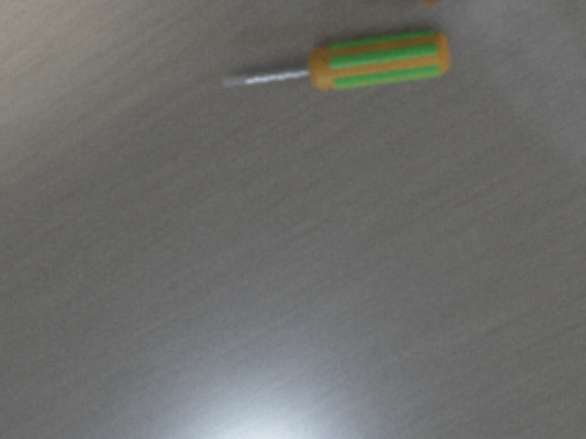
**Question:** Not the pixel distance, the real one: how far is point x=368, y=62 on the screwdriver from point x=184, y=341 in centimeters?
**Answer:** 17.4 centimetres

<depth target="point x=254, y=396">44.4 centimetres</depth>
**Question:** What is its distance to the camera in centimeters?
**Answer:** 44.4 centimetres

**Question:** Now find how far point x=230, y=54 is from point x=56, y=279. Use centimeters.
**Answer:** 14.5 centimetres

